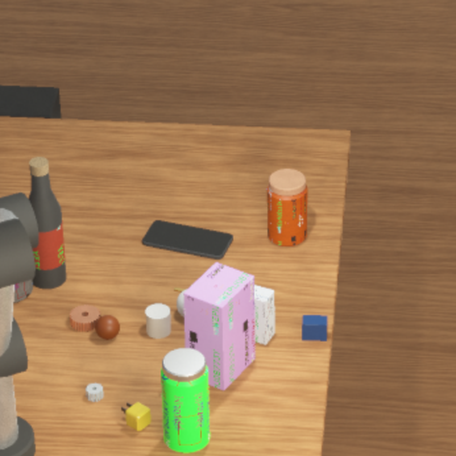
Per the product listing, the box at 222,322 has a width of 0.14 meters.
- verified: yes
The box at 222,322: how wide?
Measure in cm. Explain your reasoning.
True size = 14.0 cm (your figure)
So the width is 14.0 cm.
